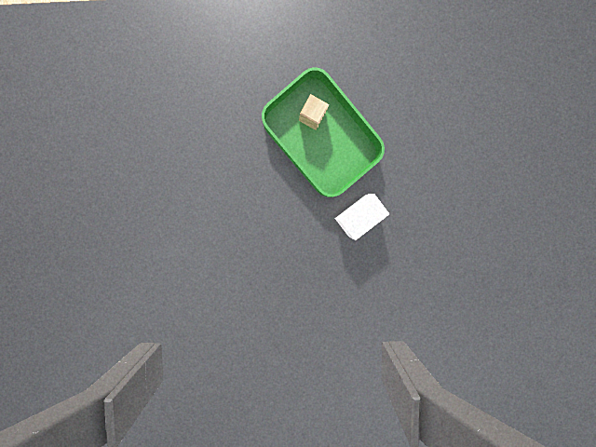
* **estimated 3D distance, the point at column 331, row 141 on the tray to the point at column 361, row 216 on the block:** 9.3 cm
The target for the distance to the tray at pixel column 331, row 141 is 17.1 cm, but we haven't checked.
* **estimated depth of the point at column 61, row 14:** 37.3 cm
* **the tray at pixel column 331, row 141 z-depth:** 38.7 cm
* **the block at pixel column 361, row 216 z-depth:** 35.8 cm
